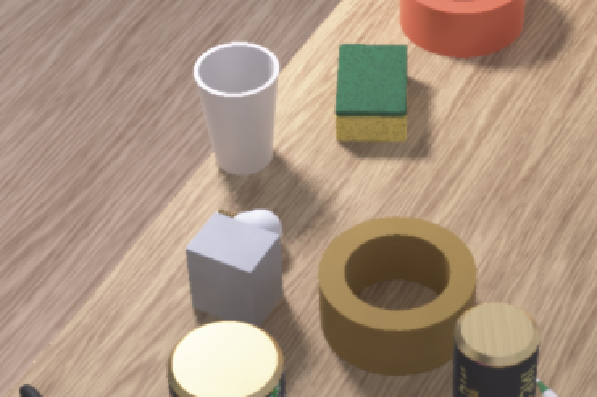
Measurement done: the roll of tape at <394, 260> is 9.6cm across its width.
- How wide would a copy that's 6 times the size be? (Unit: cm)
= 57.6
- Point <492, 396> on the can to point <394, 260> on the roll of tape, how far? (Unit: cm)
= 19.6
